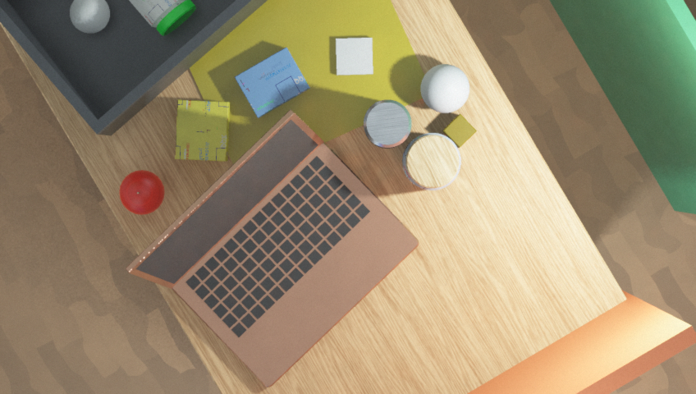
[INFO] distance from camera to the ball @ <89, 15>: 226 cm
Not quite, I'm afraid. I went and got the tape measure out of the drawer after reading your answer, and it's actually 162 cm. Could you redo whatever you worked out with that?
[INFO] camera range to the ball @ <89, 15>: 162 cm
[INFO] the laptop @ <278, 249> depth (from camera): 166 cm
